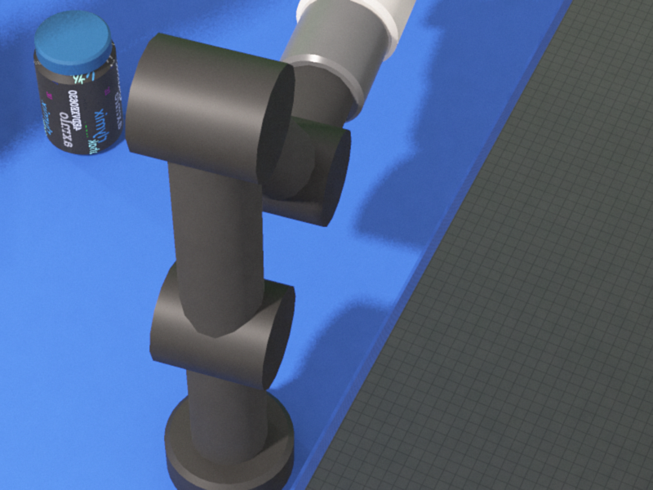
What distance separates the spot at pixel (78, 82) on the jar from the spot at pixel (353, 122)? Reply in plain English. The direct distance between the spot at pixel (78, 82) on the jar and the spot at pixel (353, 122) works out to 226 millimetres.
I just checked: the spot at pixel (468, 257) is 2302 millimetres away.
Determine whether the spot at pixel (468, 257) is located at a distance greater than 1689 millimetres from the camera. Yes.
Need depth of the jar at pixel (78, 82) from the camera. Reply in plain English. Seen from the camera, the jar at pixel (78, 82) lies at a depth of 1370 millimetres.
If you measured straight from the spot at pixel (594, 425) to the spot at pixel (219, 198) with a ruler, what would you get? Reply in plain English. The spot at pixel (594, 425) and the spot at pixel (219, 198) are 1226 millimetres apart.
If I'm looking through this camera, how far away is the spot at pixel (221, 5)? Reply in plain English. The camera sees the spot at pixel (221, 5) at a depth of 1543 millimetres.
